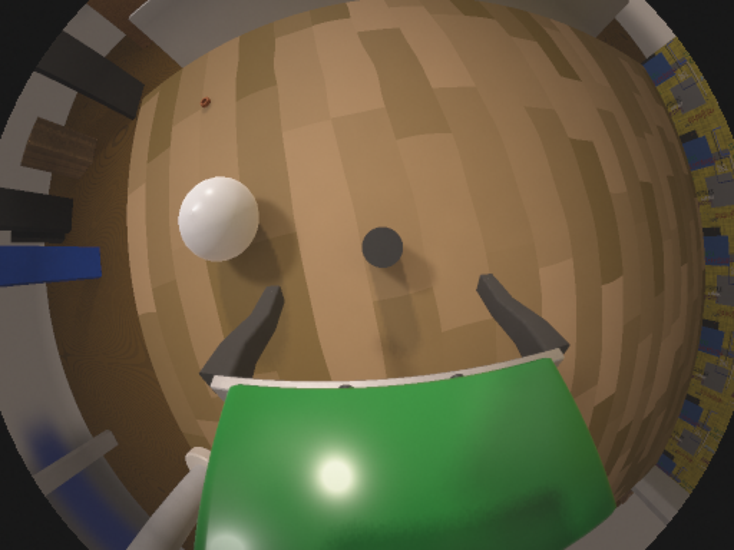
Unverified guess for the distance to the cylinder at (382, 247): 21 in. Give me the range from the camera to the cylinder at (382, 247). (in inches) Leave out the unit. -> 6.4
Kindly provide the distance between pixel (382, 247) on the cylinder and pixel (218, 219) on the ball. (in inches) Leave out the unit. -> 4.7
